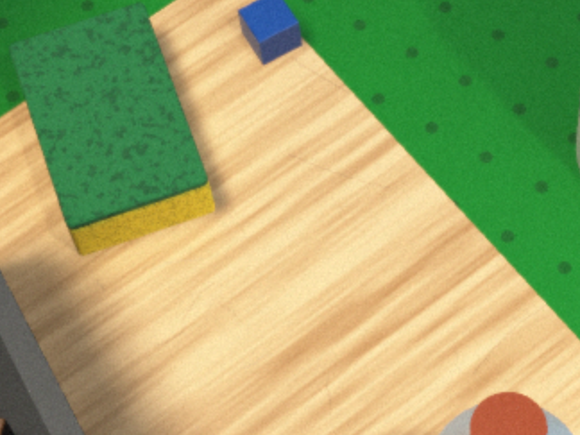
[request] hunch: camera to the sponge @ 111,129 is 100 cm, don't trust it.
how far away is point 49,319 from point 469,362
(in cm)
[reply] 21.1 cm
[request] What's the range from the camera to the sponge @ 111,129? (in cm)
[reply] 98.2 cm
